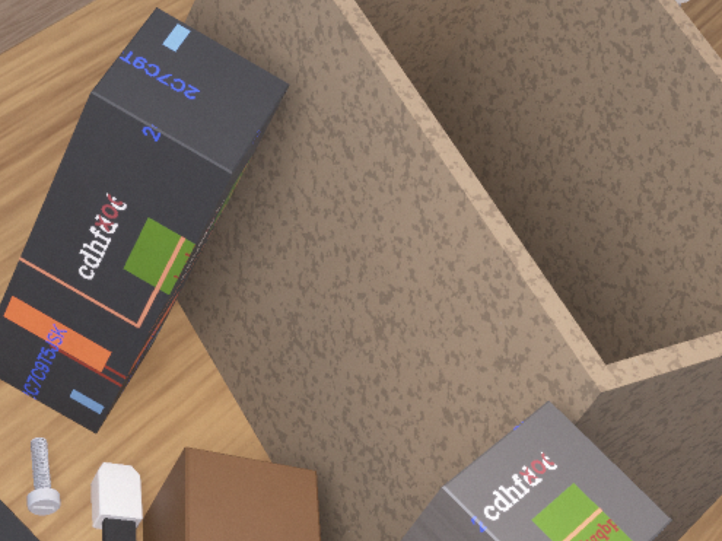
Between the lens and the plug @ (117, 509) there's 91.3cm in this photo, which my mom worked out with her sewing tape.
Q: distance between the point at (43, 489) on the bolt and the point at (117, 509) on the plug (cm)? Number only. 3.6
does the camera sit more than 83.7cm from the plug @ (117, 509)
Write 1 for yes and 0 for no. 1
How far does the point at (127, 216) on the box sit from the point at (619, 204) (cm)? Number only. 29.3
